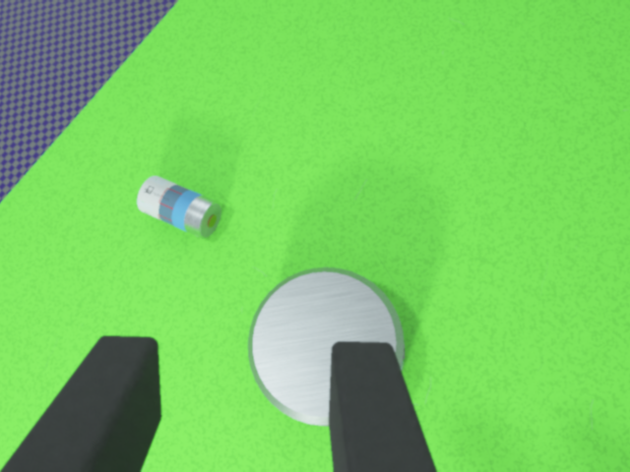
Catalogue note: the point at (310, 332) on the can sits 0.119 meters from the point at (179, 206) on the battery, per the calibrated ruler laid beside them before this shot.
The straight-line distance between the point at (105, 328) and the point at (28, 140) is 1.126 meters.
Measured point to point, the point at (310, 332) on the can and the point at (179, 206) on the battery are 0.119 meters apart.
